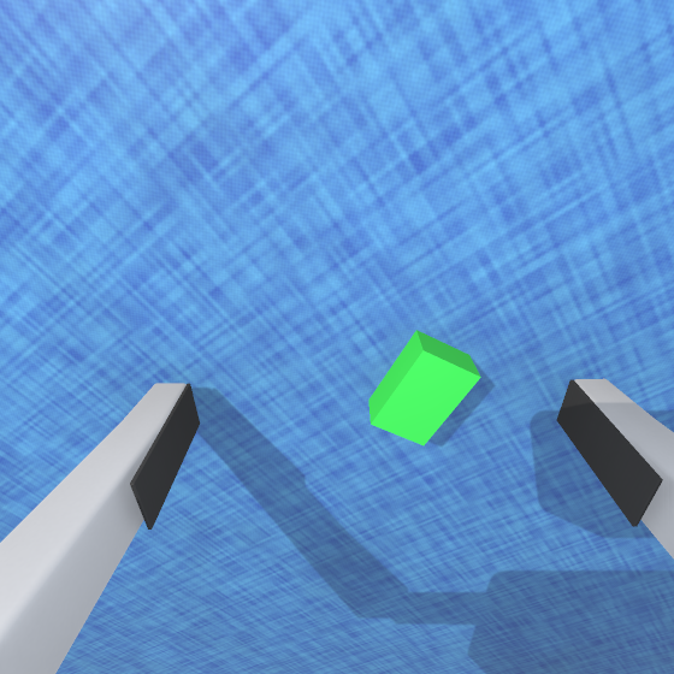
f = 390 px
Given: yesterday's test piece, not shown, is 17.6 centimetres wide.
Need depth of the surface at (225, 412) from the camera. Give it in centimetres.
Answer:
Approximately 12.2 centimetres
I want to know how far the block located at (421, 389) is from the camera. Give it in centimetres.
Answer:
Approximately 10.3 centimetres
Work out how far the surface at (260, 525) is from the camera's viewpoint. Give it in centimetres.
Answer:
Approximately 14.8 centimetres
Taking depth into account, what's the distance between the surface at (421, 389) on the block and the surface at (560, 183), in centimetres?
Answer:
Approximately 5.8 centimetres
